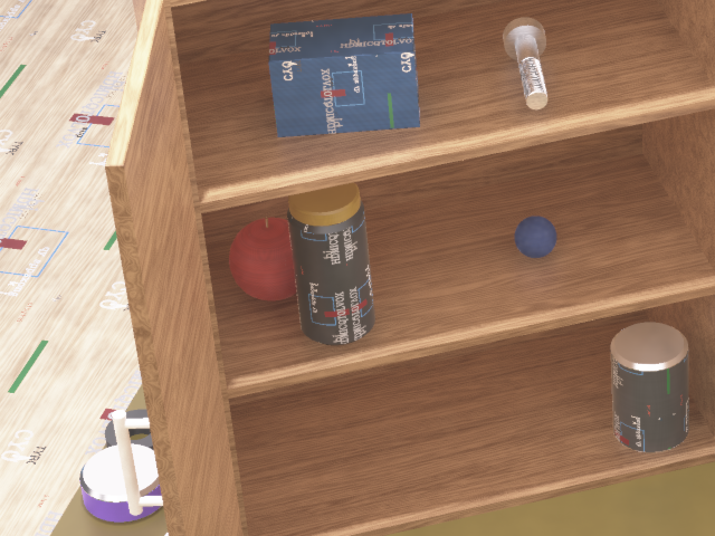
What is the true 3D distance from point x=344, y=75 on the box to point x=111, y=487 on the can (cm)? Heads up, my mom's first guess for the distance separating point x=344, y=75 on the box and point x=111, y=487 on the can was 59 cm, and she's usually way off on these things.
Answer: Approx. 52 centimetres.
